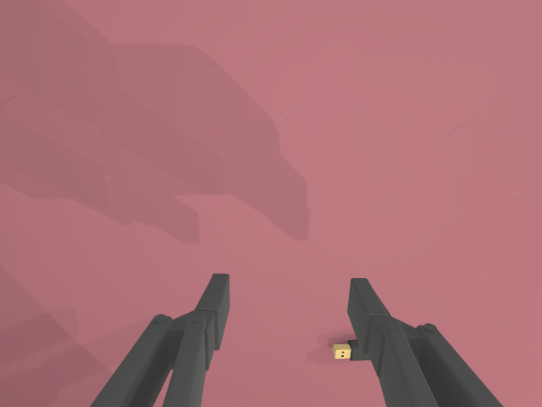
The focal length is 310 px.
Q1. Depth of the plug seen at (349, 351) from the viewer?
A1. 0.234 meters

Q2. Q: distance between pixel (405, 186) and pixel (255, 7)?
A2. 0.146 meters

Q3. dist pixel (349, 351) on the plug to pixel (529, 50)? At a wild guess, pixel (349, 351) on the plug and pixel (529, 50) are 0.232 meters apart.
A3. 0.235 meters

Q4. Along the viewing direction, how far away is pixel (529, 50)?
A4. 0.192 meters

